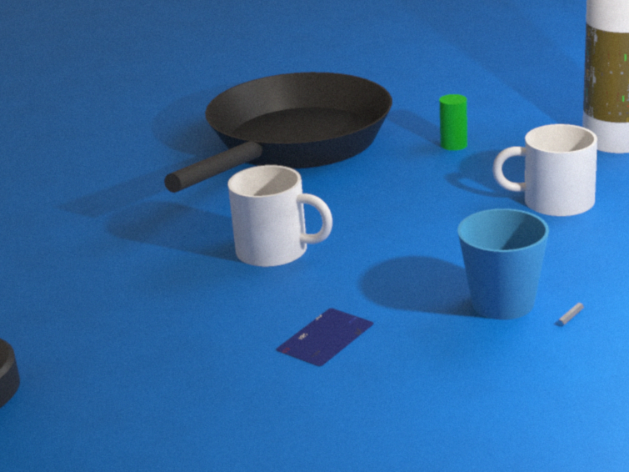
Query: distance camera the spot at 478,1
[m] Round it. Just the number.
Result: 2
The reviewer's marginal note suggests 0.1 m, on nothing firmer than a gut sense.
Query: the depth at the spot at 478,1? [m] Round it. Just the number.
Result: 2
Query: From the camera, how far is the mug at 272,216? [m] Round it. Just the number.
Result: 1.2
